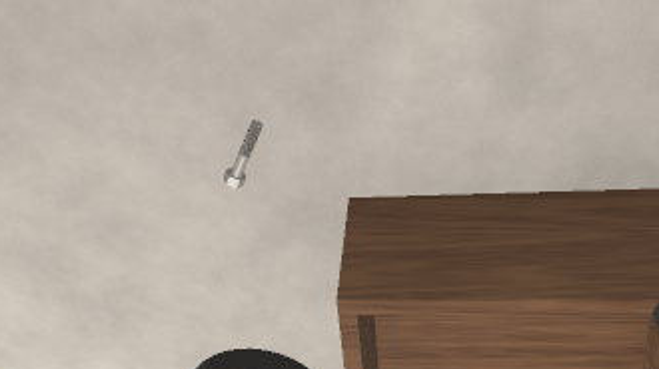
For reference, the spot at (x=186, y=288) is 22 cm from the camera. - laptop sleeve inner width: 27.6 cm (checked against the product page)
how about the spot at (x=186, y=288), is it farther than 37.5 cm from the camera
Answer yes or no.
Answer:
No.
